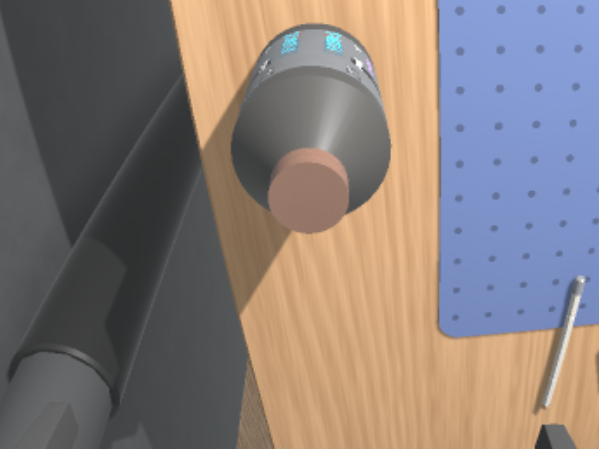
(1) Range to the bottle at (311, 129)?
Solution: Approximately 255 millimetres.
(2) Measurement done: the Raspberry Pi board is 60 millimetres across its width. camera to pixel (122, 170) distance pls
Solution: 706 millimetres or so.
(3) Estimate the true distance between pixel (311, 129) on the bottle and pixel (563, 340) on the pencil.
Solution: Roughly 291 millimetres.
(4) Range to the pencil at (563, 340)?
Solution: Roughly 444 millimetres from the viewpoint.
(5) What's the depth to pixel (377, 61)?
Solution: 358 millimetres, roughly.
